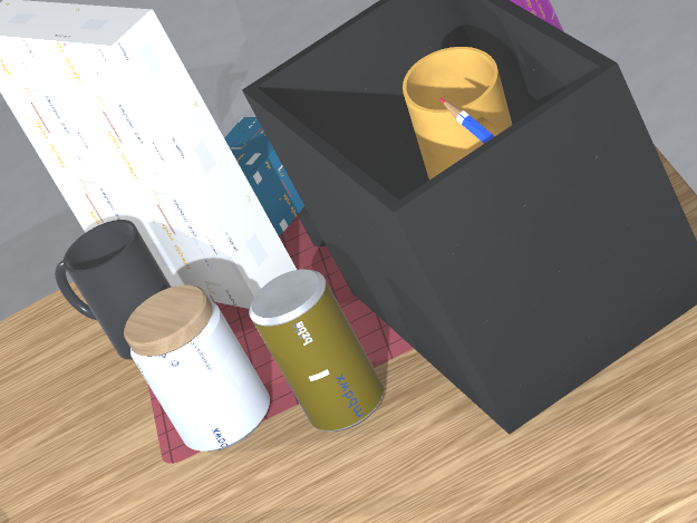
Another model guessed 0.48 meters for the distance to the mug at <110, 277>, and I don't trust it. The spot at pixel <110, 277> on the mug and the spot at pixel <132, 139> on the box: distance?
Roughly 0.12 meters.
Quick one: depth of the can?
Roughly 1.98 meters.
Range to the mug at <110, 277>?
Roughly 2.19 meters.
